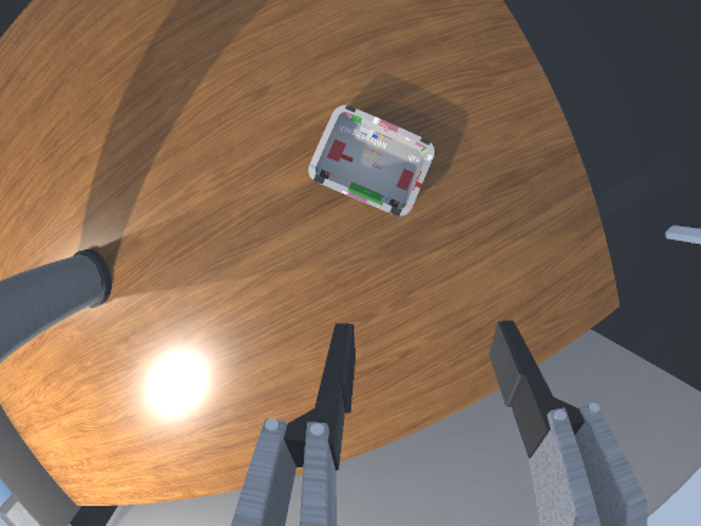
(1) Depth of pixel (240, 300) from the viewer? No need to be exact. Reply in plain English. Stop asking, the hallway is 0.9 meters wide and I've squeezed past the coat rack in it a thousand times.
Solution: The distance from the camera to pixel (240, 300) is 0.42 meters.
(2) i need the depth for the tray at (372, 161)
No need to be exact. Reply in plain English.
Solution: The scene depth at the tray at (372, 161) is 0.39 meters.
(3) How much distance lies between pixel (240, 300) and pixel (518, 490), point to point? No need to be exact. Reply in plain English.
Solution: Pixel (240, 300) and pixel (518, 490) are 0.5 meters apart.
